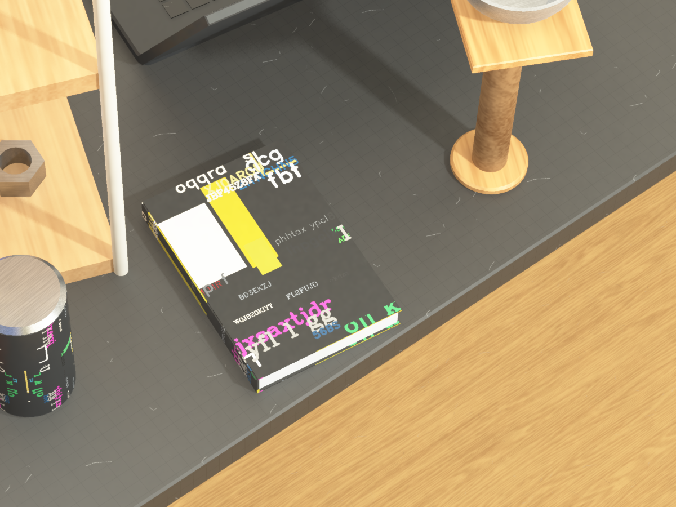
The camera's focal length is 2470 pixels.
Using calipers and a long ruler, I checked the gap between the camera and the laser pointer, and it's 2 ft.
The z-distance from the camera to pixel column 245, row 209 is 6 ft.
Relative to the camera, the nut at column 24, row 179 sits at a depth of 6 ft.
